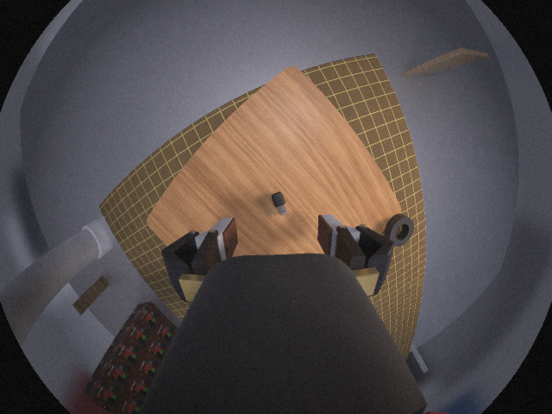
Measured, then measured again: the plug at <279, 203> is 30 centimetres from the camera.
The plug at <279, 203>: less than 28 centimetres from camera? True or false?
False
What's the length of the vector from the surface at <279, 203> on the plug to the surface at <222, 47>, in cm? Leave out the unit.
153
